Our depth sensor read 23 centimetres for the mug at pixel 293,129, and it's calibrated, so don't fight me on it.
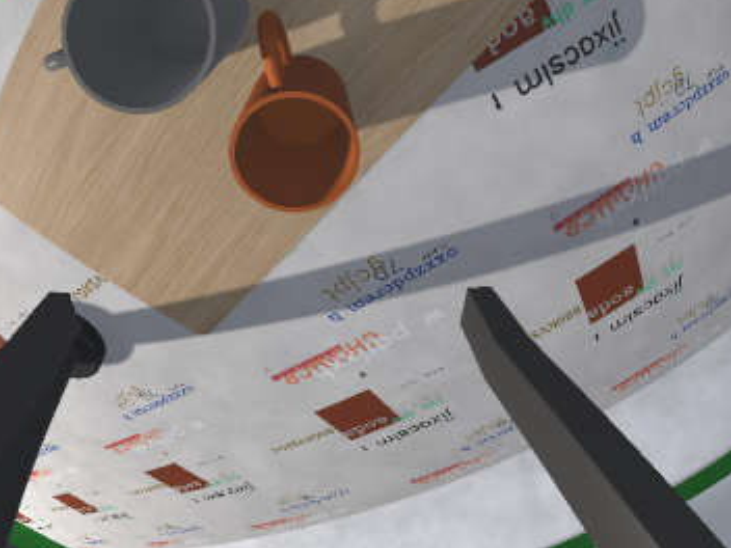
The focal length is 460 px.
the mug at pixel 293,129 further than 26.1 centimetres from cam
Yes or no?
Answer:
No
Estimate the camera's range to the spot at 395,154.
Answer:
24.8 centimetres
